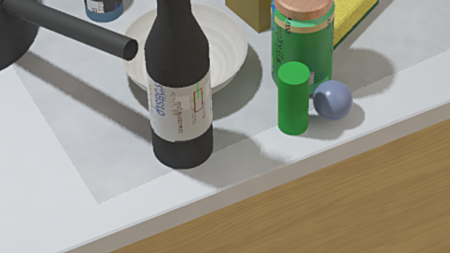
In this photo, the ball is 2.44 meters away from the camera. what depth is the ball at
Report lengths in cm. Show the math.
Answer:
Distance from the camera = 244.0 cm (as stated)
So the depth is 244.0 cm.
